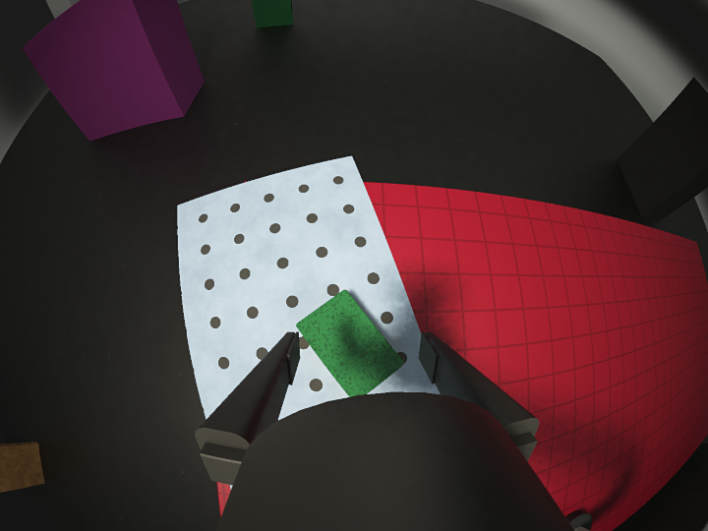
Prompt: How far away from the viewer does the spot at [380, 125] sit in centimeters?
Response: Measured from the camera, the spot at [380, 125] is 122.3 centimeters away.

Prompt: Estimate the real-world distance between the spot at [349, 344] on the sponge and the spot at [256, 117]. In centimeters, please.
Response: In the real scene, the spot at [349, 344] on the sponge and the spot at [256, 117] are separated by 135.1 centimeters, point to point.

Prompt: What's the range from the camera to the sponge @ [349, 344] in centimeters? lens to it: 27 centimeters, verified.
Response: The depth of the sponge @ [349, 344] is 27 centimeters.

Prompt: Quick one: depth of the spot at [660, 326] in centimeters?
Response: The camera sees the spot at [660, 326] at a depth of 32.2 centimeters.

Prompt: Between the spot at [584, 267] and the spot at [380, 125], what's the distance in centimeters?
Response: Straight-line distance, the spot at [584, 267] to the spot at [380, 125]: 113.6 centimeters.

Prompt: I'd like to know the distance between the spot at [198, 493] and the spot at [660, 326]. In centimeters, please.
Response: Straight-line distance, the spot at [198, 493] to the spot at [660, 326]: 143.2 centimeters.

